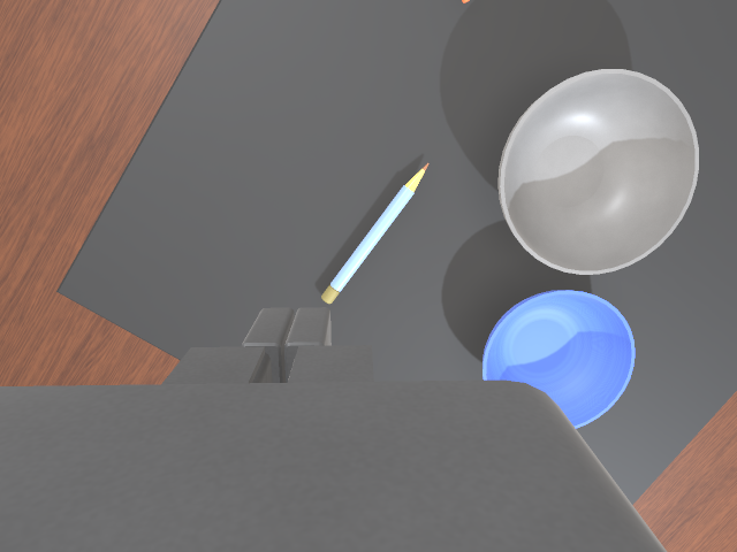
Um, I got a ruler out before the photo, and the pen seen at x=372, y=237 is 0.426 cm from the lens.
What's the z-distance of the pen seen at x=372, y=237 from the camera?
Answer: It looks closer to 0.426m, so I'd double-check that 0.426 cm.
